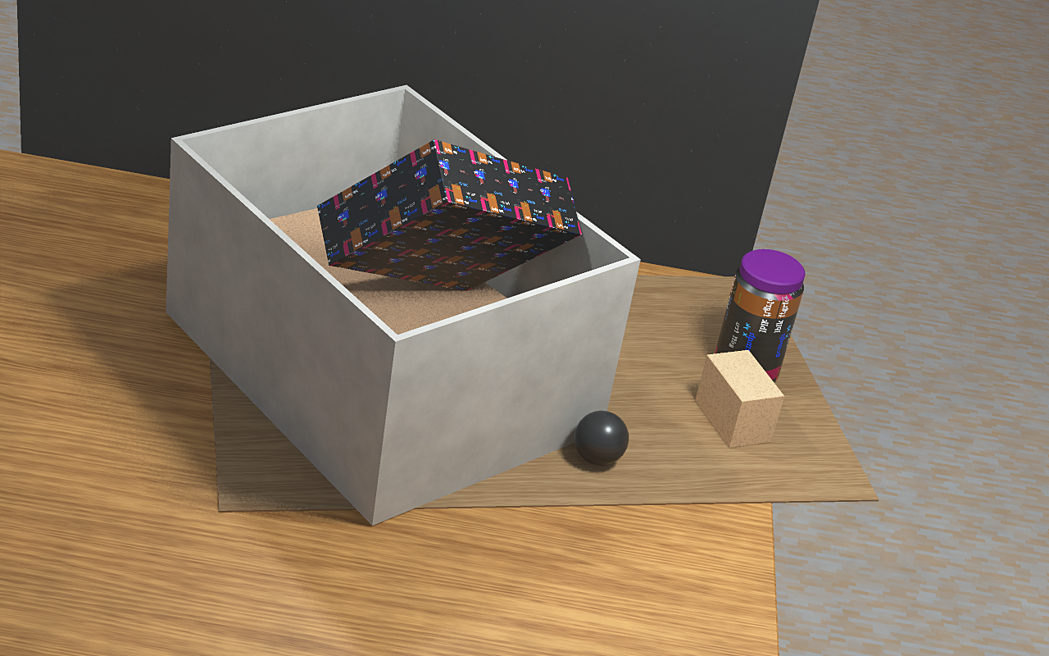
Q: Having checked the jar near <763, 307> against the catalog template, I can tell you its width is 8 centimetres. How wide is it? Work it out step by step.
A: True size ≈ 8.0 cm (as stated)
There's nothing to calculate: the width is 8.0 cm.
